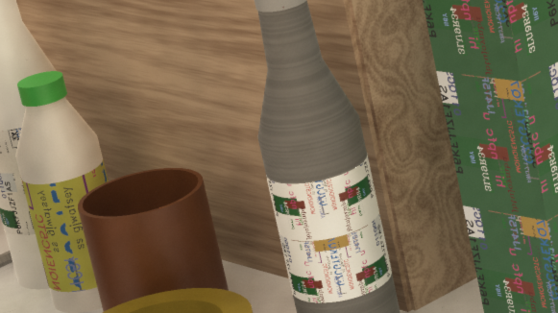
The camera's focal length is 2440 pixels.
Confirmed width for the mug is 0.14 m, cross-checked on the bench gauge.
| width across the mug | 0.14 m |
